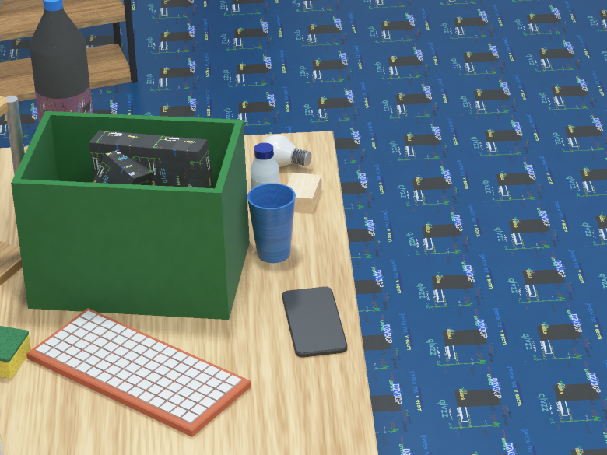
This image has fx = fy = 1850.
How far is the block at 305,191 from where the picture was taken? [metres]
around 2.9 m

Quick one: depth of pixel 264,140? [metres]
around 3 m

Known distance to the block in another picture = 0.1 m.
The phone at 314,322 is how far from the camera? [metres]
around 2.7 m

